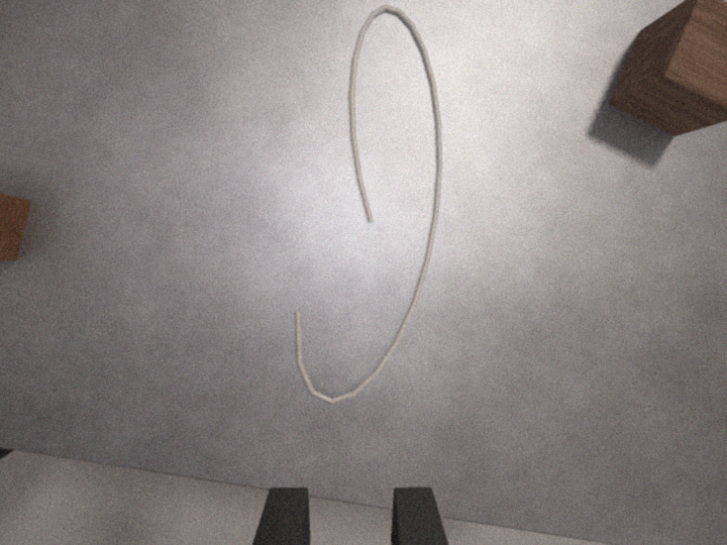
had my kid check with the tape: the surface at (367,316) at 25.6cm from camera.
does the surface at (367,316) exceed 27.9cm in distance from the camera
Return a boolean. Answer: false
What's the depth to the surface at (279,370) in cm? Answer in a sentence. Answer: In camera coordinates, the surface at (279,370) has a depth of 25.4cm.
